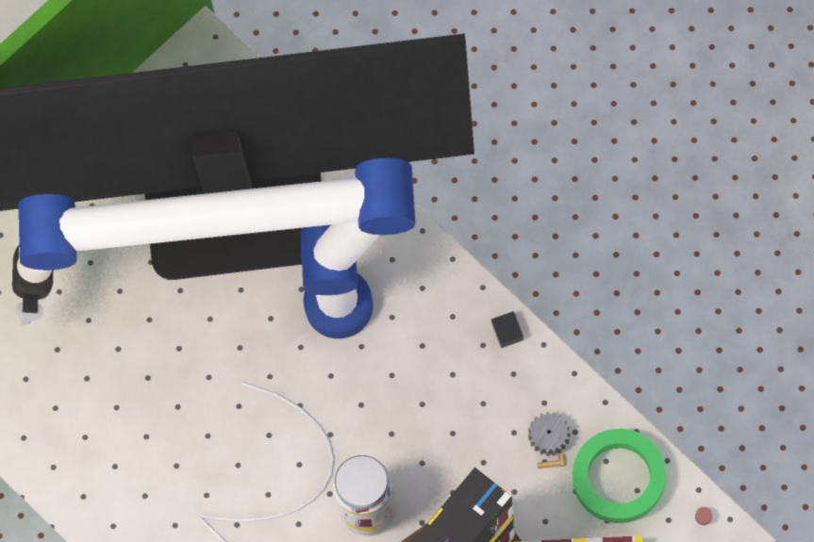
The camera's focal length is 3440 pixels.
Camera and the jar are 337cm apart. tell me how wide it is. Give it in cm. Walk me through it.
Distance from the camera ≈ 337.0 cm (your figure)
Endpoints: (337, 502), (392, 488)
Span in pixels = sqrt((392 - 337)^2 + (502 - 488)^2) = 57 px
Physical span = distance from the camera * span in pixels / focal length = 337.0 * 57 / 3440 = 5.6 cm
